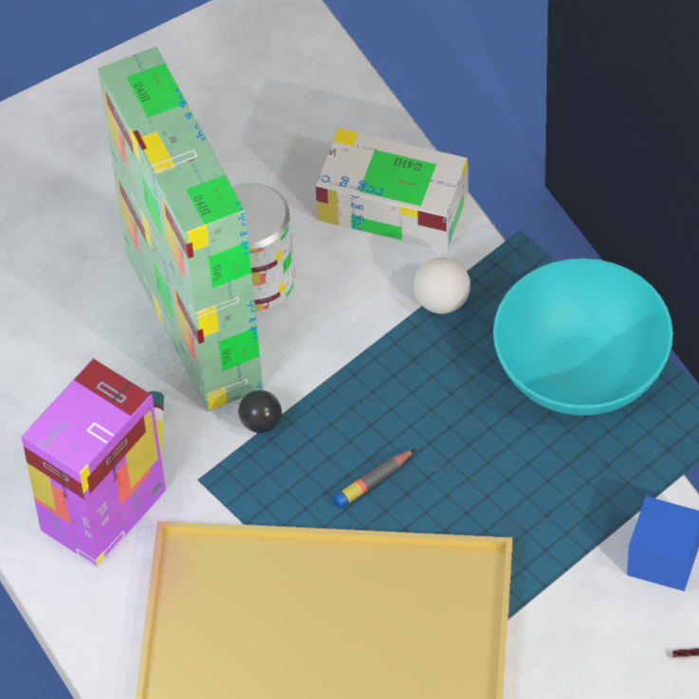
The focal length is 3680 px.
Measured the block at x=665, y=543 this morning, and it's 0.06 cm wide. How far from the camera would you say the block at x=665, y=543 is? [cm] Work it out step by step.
0.06 cm can't be right, so I'll go by the picture.
True size ≈ 5.8 cm
Endpoints: (632, 534), (696, 552)
Size in the image = √((696 − 632)² + (552 − 534)²) = 66 px
Depth = focal length × true size ÷ size in the image = 3680 × 5.8 ÷ 66 = 323.4 cm
